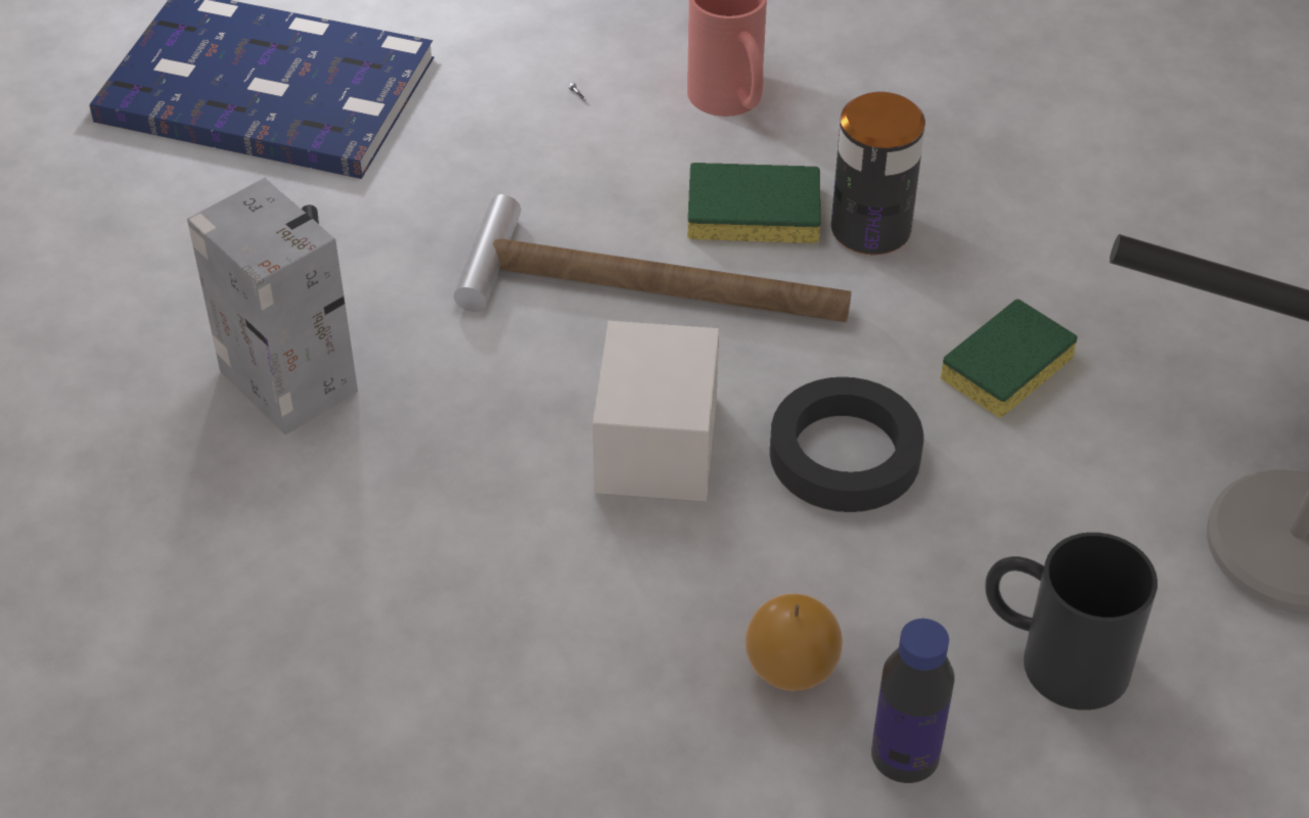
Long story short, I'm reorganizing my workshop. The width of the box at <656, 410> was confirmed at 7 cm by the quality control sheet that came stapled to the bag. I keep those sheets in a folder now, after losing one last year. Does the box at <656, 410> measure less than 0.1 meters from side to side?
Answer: Yes
